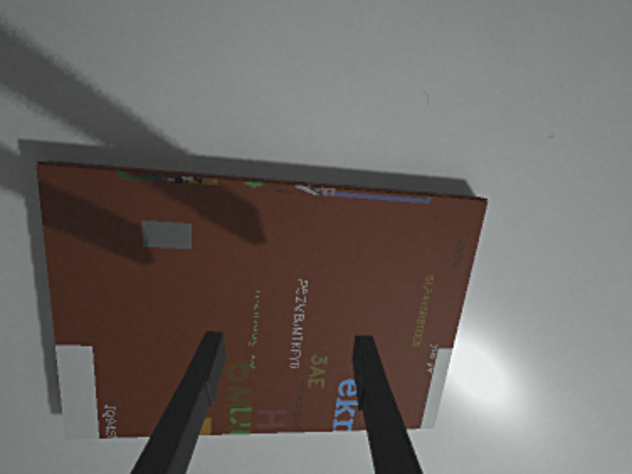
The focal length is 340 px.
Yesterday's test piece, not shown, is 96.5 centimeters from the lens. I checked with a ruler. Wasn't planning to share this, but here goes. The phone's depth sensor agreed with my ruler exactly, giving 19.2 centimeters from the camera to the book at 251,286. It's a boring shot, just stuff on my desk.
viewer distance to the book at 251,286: 19.2 centimeters
